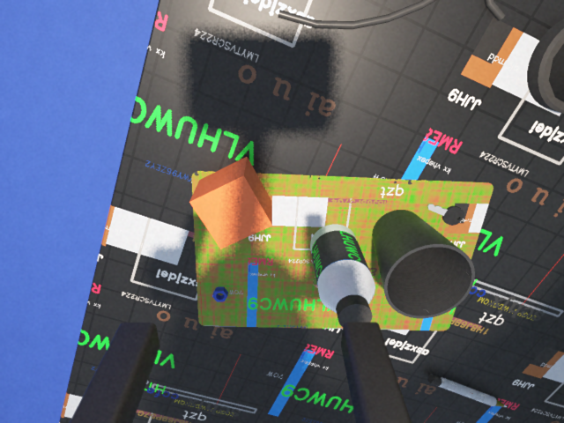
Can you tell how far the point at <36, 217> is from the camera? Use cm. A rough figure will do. around 135 centimetres
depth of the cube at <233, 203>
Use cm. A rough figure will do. around 36 centimetres
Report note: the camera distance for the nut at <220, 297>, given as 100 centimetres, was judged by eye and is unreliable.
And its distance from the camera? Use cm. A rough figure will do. around 47 centimetres
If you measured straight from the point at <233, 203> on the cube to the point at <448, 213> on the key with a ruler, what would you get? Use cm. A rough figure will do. around 25 centimetres
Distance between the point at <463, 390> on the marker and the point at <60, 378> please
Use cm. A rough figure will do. around 175 centimetres
